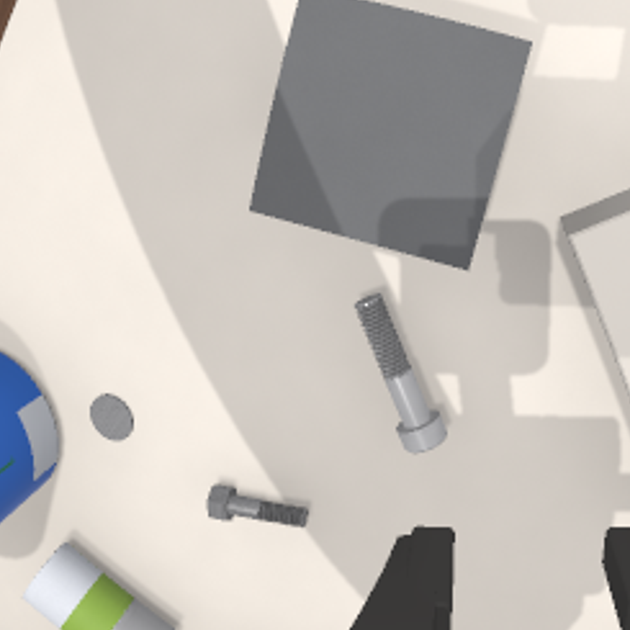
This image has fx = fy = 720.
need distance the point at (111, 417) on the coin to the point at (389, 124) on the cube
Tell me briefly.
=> About 16.9 cm apart.
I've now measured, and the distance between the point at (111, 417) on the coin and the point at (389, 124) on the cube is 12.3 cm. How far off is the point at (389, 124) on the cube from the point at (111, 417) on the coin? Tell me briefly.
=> Based on your figure, 12.3 cm.
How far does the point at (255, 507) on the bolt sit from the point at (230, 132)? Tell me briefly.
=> 9.7 cm
